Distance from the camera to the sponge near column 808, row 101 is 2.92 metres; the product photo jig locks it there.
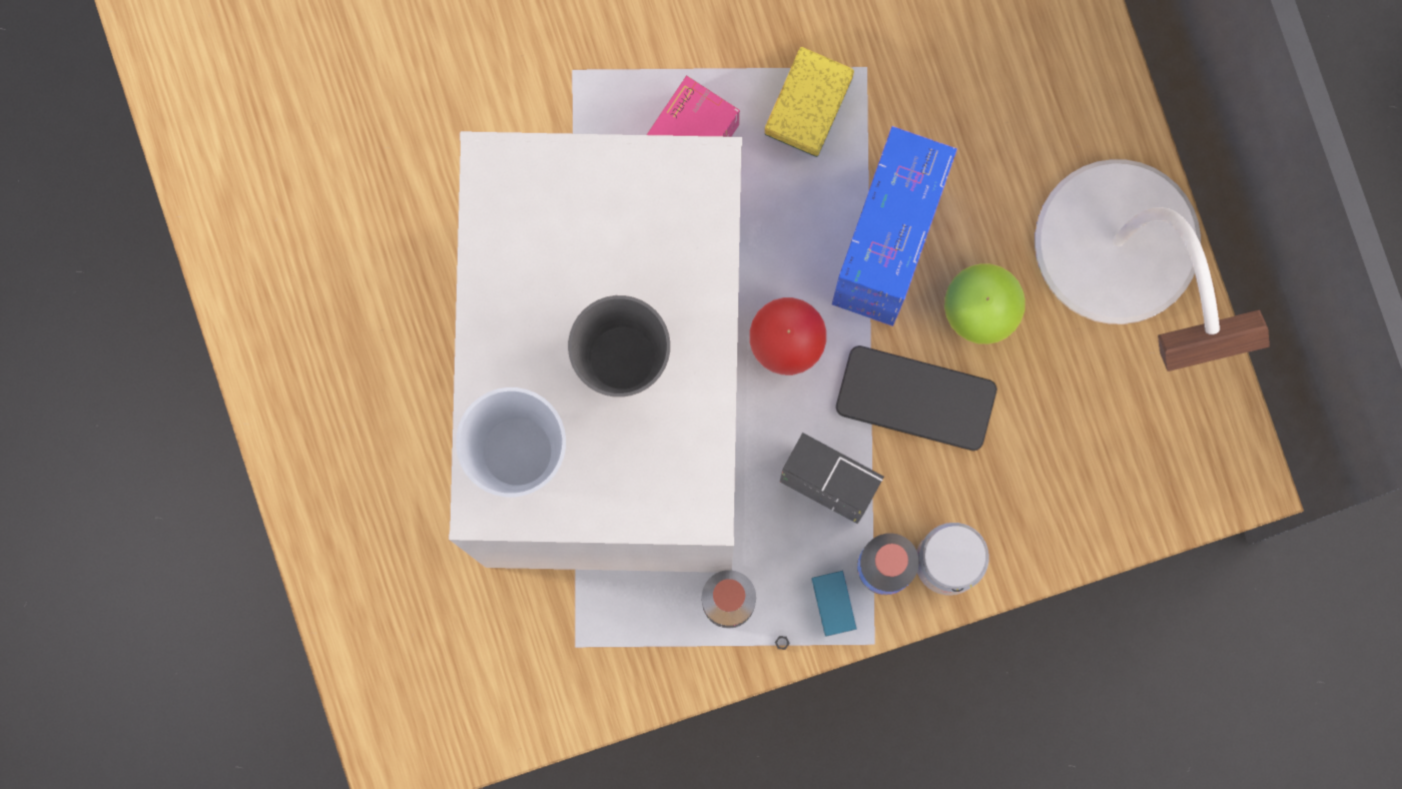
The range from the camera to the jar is 2.83 metres.
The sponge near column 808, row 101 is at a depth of 2.92 metres.
